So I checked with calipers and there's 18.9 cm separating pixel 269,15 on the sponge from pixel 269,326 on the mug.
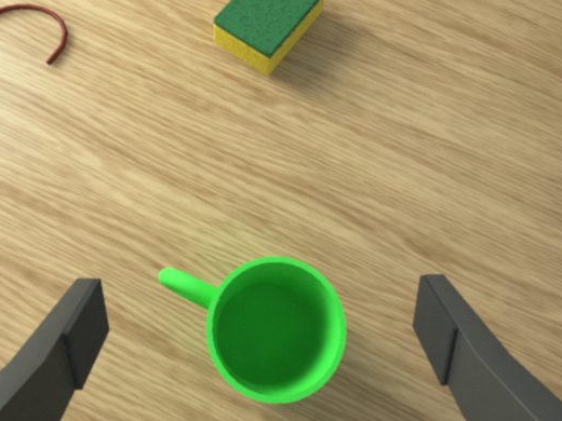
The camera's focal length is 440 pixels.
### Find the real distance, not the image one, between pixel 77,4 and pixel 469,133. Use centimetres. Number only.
27.7

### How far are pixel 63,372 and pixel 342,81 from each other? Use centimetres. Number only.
26

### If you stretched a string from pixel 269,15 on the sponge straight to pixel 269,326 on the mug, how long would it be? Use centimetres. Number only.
18.9

